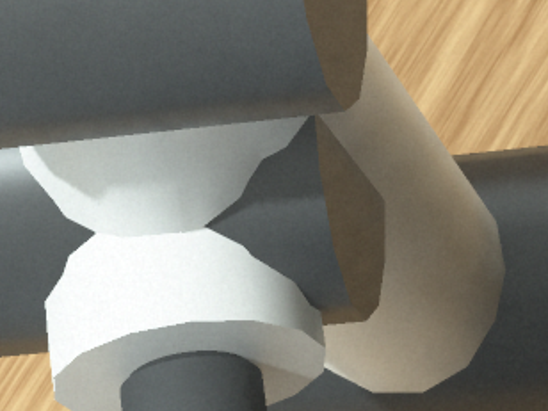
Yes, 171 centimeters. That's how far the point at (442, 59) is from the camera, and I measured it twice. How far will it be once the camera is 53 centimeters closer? 118 centimeters
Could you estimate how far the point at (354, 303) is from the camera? around 123.3 centimeters
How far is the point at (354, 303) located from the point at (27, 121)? around 16.6 centimeters
